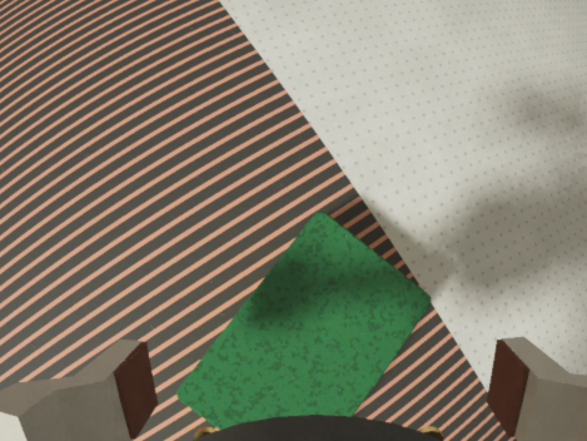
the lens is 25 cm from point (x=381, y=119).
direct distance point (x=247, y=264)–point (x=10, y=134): 17.9 cm
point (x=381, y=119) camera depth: 25 cm
